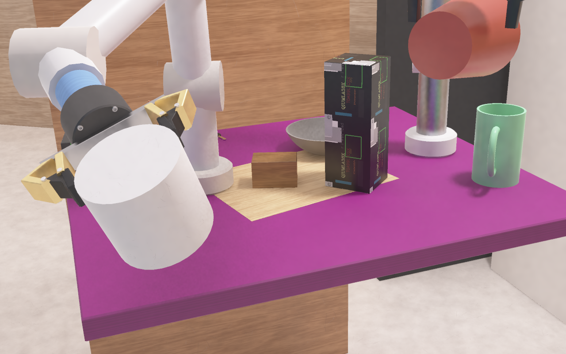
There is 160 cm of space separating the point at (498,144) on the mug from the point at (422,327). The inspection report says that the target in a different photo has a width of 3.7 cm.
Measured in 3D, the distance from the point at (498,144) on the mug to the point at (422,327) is 160 cm.
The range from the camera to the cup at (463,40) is 76.9 cm.
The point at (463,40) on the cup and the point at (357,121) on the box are 47.3 cm apart.
